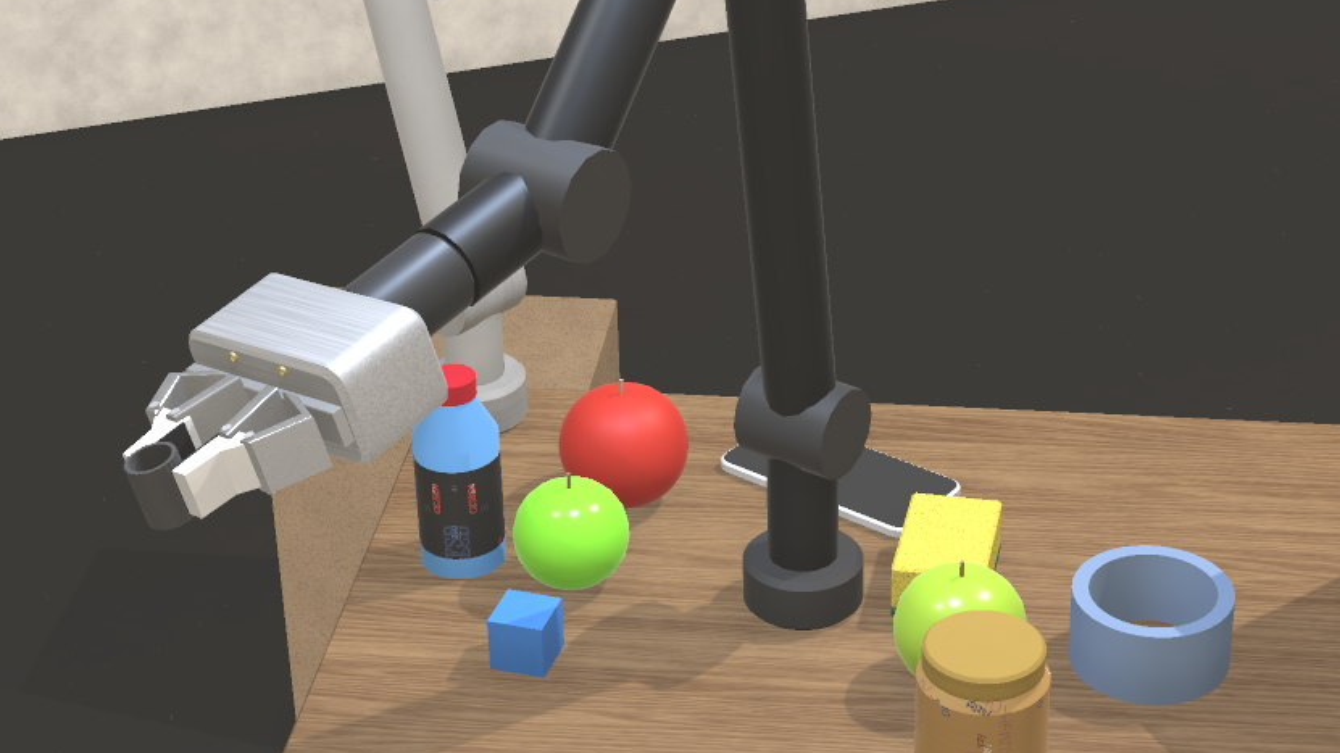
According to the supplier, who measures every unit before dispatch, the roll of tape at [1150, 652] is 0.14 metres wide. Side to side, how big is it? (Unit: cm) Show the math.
Real span = 14.0 cm (as stated)
Answer: 14.0 cm
